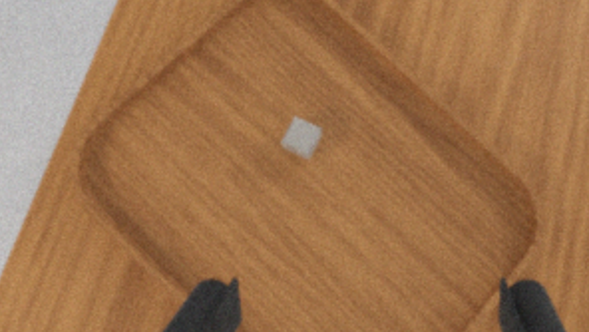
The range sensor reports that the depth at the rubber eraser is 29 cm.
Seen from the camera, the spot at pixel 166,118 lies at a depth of 39 cm.
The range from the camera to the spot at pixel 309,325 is 36 cm.
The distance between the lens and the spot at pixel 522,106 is 38 cm.
